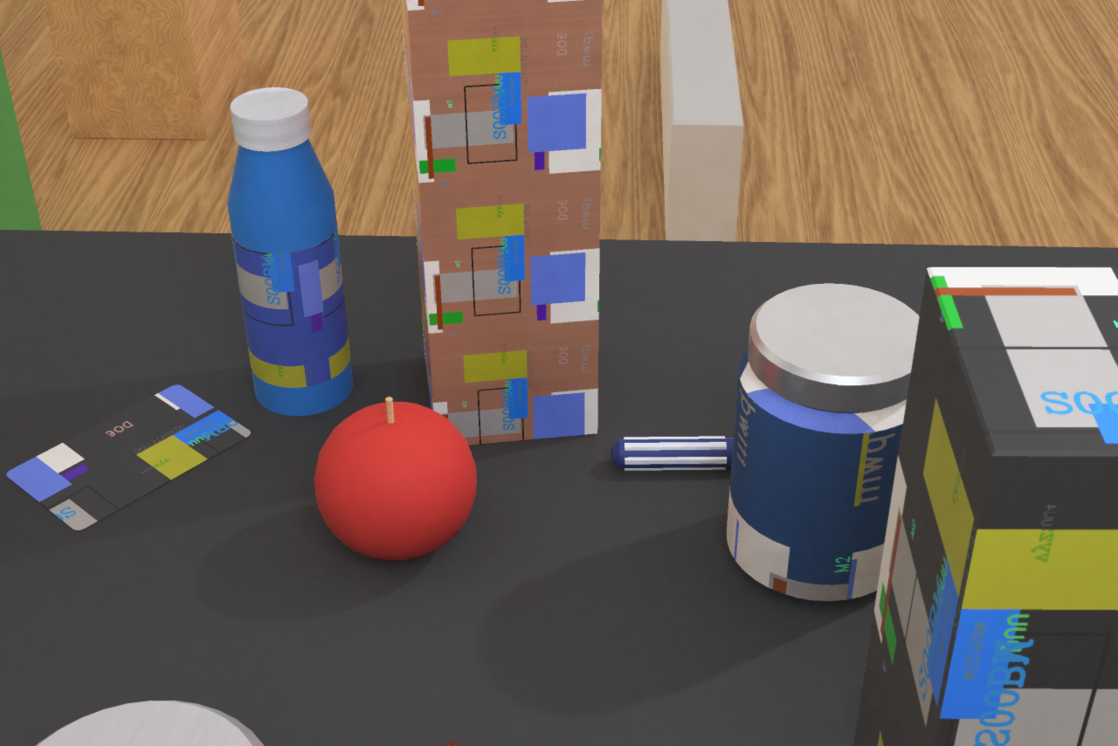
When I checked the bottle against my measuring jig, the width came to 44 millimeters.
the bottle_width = 44 millimeters
